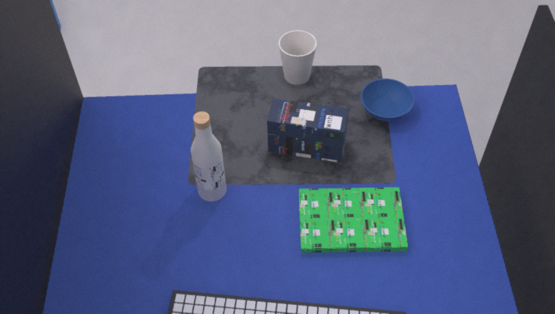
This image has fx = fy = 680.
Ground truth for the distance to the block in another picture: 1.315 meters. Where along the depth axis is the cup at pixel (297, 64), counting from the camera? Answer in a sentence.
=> The camera sees the cup at pixel (297, 64) at a depth of 1.555 meters.
